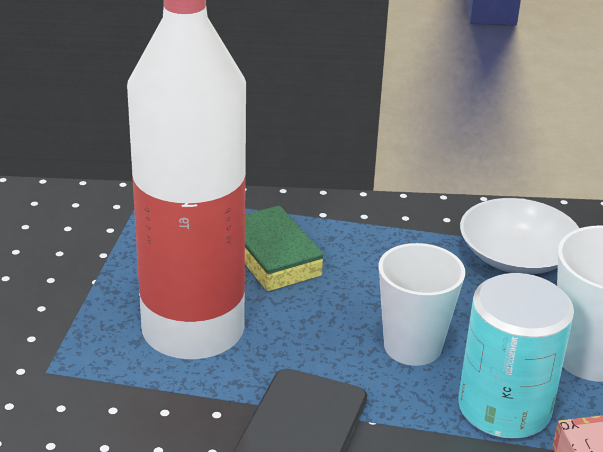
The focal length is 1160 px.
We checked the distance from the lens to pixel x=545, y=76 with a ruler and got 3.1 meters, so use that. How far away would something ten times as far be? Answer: 31 meters
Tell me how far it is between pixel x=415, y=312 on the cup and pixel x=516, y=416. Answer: around 0.113 meters
